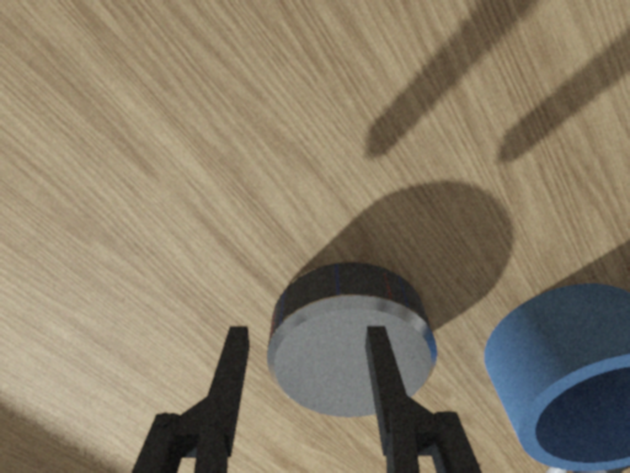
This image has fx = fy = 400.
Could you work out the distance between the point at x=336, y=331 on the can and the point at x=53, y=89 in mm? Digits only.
158
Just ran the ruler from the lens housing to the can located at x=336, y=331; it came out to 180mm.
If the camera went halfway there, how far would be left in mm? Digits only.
90
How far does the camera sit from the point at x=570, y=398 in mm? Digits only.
242
